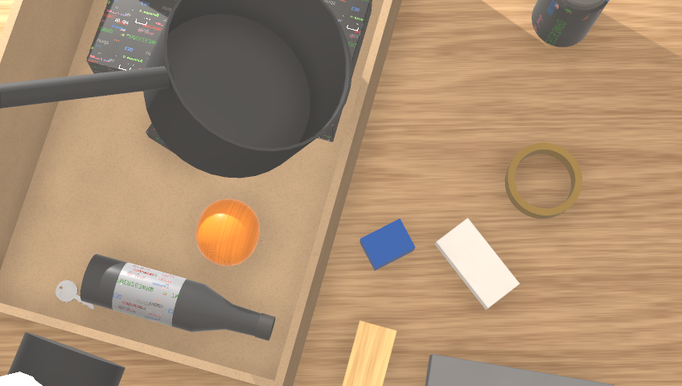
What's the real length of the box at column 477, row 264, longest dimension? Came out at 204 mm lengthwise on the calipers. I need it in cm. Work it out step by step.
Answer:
Actual span = 20.4 cm (given)
So the length is 20.4 cm.
